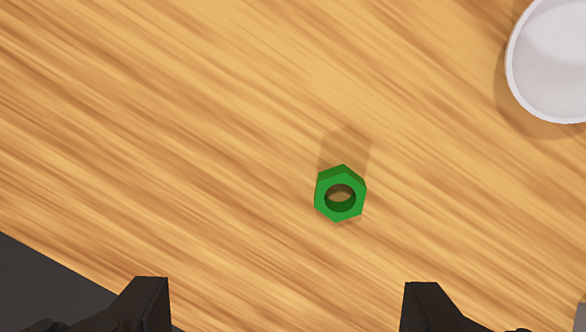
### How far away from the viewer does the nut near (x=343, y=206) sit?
27.8 centimetres

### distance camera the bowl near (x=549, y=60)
24.4 centimetres

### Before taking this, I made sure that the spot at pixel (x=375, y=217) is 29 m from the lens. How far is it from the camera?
Roughly 29 centimetres. The 29 m figure must have the wrong number or unit.

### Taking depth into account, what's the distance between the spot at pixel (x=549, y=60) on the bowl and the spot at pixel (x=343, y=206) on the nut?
15.4 centimetres

